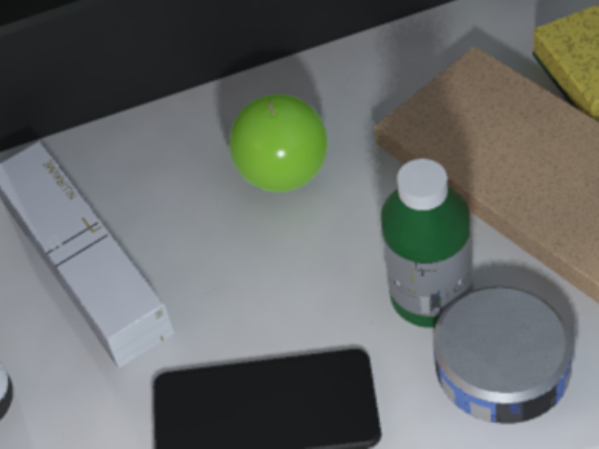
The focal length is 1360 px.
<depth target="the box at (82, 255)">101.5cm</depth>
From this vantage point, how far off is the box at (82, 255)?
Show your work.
Distance from the camera = 101.5 cm (your figure)
Answer: 101.5 cm
